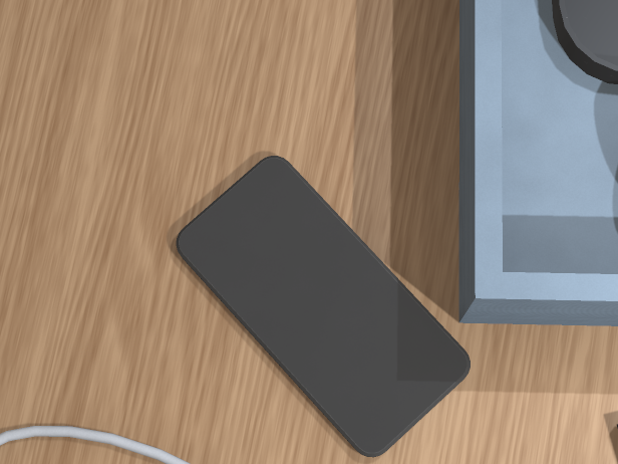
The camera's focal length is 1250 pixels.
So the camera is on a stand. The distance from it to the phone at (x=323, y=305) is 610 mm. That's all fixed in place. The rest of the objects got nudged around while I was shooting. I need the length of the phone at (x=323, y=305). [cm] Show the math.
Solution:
Distance from the camera ≈ 61.0 cm, as given
Opposite edges: (221, 195), (424, 415)
Span in the image = √((424 - 221)² + (415 - 195)²) = 299 px
Physical span = distance from the camera × span in the image / focal length = 61.0 × 299 / 1250 = 14.6 cm
